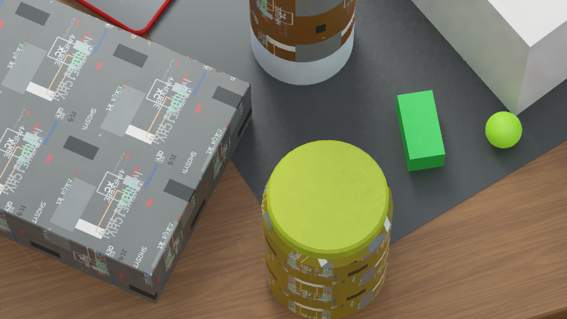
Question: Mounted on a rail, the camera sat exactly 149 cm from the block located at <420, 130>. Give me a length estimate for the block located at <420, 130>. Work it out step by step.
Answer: Depth ≈ 149.0 cm (your figure)
Edges: (412, 92), (427, 167)
Span in pixels = √((427 − 412)² + (167 − 92)²) = 76 px
Focal length ≈ 2350 px
True span = depth × span in pixels / focal length = 149.0 × 76 / 2350 = 4.8 cm
